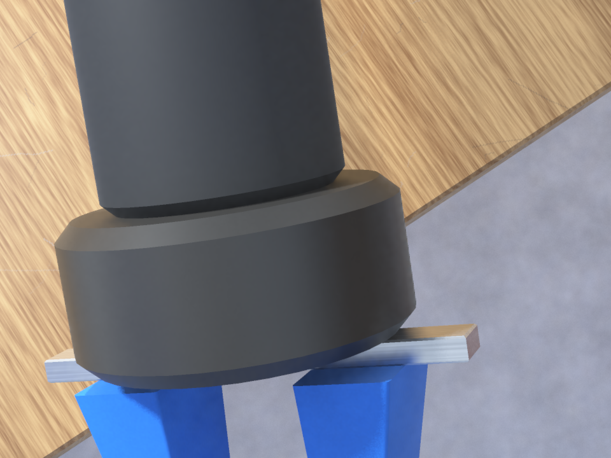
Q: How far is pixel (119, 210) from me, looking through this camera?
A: 10.5 inches
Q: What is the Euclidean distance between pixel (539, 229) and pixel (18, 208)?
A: 33.1 inches
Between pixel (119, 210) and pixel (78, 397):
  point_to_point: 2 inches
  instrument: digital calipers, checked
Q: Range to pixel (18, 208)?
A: 23.4 inches
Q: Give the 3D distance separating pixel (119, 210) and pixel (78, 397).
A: 2 inches
